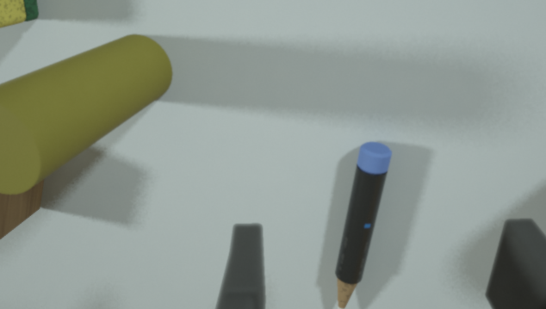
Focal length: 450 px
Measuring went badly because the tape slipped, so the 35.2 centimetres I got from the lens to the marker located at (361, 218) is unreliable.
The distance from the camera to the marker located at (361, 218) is 17.3 centimetres.
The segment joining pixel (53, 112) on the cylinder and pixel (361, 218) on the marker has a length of 11.1 centimetres.
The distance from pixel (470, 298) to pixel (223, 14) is 15.4 centimetres.
